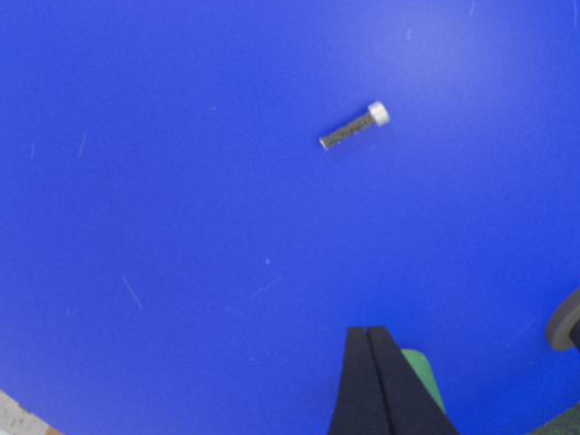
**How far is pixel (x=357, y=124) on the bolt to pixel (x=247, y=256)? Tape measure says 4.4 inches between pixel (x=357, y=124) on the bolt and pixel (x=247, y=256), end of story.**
4.4 inches

